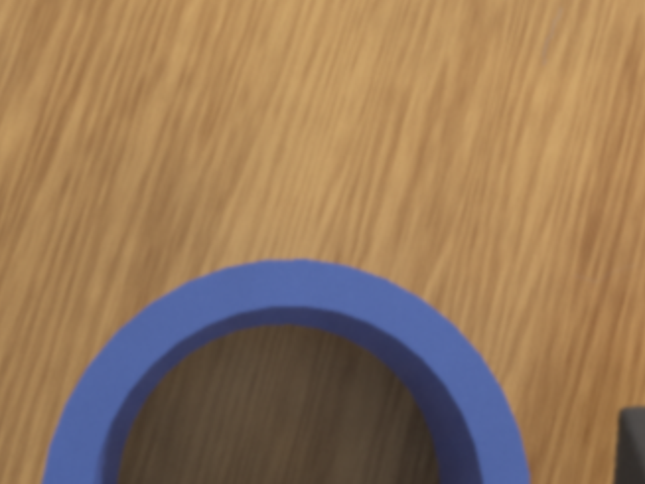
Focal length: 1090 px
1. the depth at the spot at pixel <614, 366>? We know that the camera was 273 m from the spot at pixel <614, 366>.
About 273 mm, going by the photo. Is 273 m a typo?
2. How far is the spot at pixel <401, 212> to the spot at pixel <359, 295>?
Just about 57 mm.
